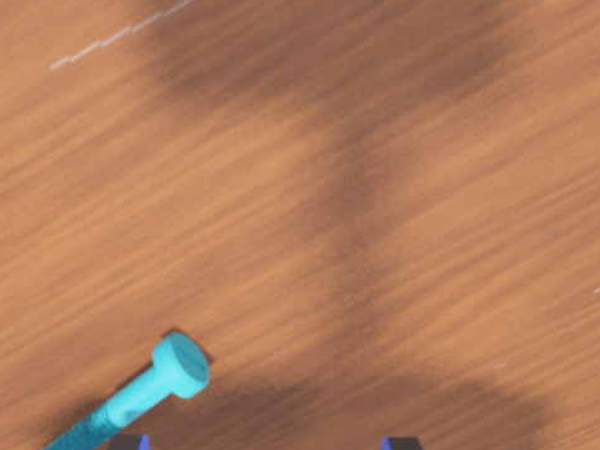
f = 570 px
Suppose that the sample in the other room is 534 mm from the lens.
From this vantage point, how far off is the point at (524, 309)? 160 mm.
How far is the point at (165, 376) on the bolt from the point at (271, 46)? 78 mm.
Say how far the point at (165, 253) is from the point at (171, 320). 20 mm.
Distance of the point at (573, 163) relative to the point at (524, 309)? 42 mm.
